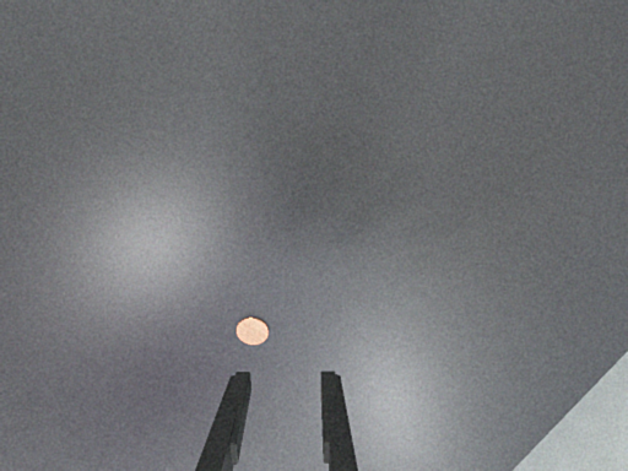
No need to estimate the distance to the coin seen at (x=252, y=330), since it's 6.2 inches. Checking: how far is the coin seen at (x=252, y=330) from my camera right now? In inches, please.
6.2 inches
